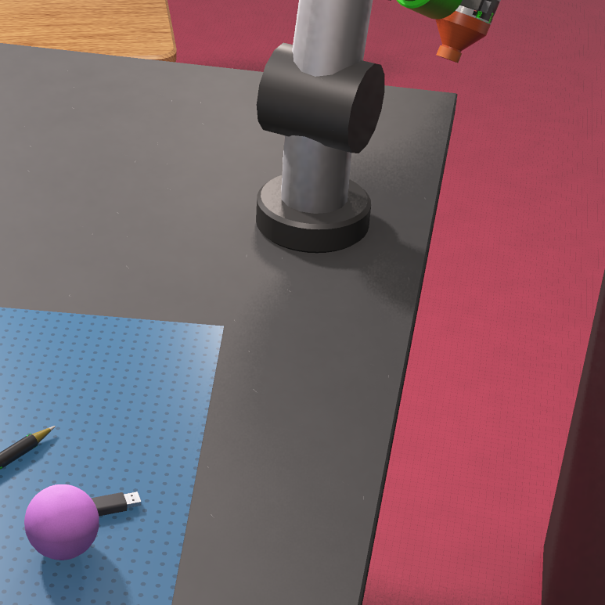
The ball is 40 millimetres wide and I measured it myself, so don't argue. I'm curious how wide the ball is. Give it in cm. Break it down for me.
Physical size = 4.0 cm (from the question)
No estimate is needed, so the answer is 4.0 cm.
